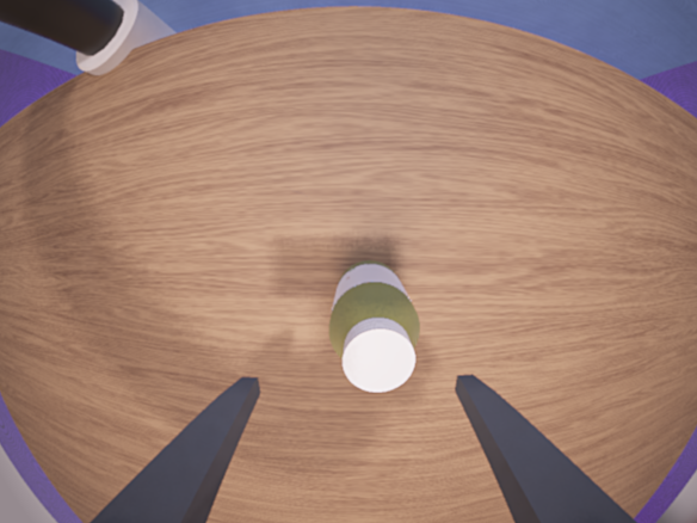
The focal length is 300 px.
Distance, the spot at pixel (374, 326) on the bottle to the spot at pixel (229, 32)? 0.254 m
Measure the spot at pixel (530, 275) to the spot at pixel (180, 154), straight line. 0.303 m
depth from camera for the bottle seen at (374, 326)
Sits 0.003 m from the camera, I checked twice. I think there's been a mix-up: it looks like 0.12 m, not 0.003 m.
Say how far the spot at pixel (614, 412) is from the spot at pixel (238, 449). 0.462 m
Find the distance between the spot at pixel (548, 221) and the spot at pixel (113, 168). 0.384 m
